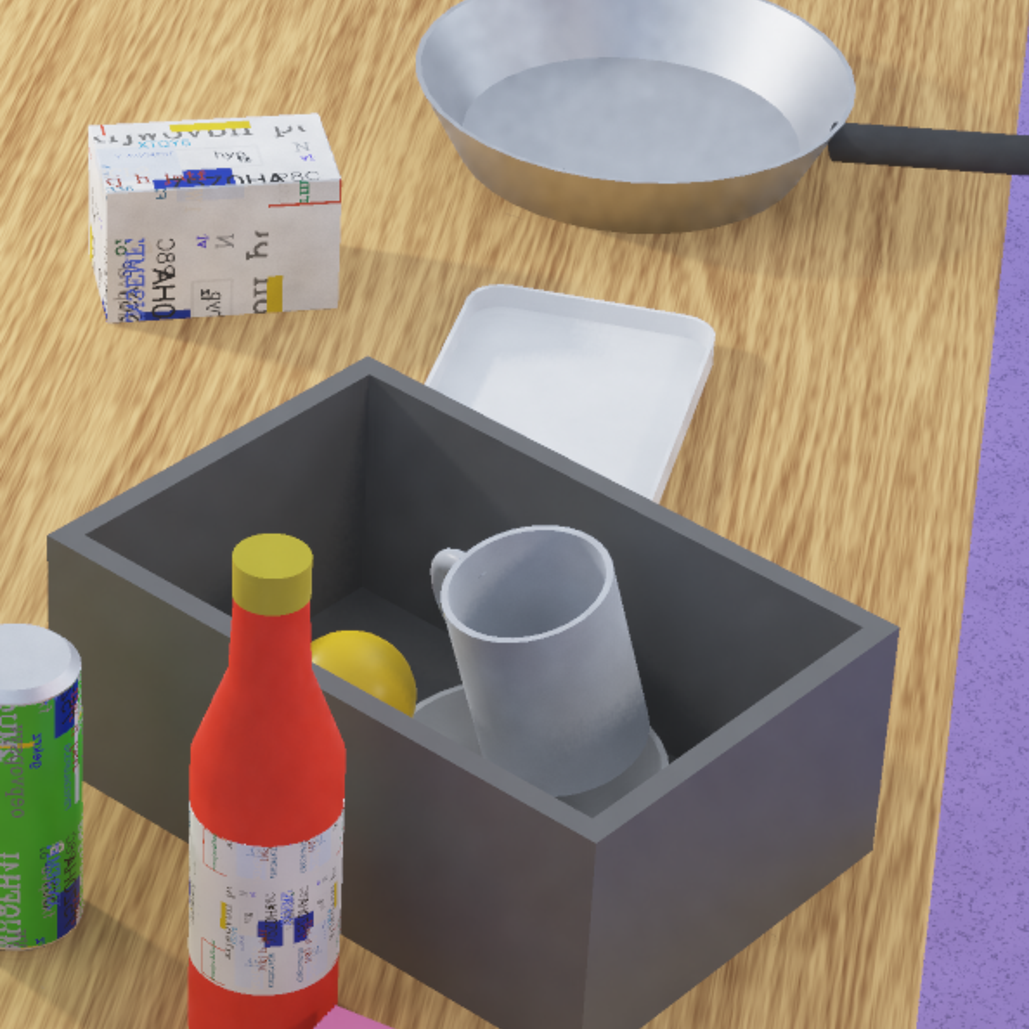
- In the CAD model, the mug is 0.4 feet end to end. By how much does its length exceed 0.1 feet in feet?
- 0.3 feet
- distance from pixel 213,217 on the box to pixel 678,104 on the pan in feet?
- 1.2 feet
